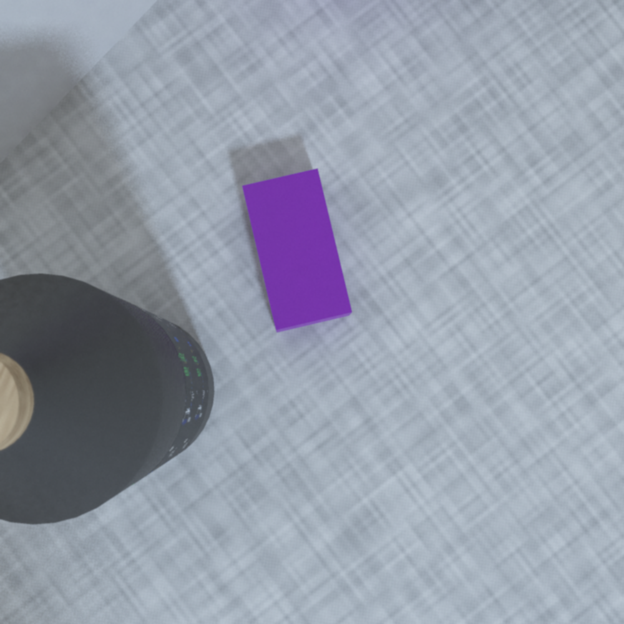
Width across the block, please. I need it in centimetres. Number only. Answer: 4.3
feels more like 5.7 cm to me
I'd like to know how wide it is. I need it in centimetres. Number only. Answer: 4.3
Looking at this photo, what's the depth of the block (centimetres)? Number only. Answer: 55.9
